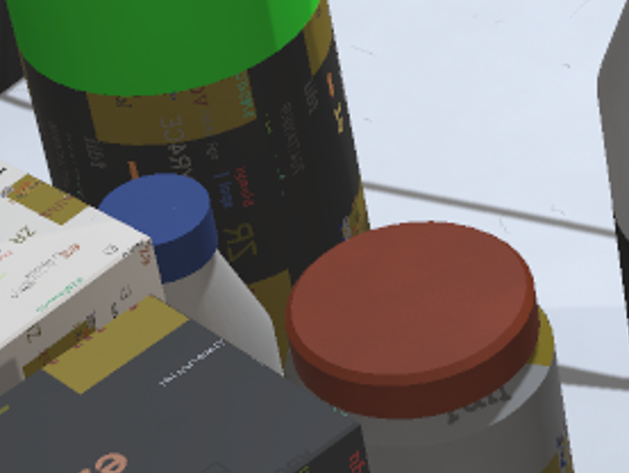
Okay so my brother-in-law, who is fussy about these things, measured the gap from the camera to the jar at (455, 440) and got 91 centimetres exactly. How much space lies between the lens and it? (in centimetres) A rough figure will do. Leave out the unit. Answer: 91
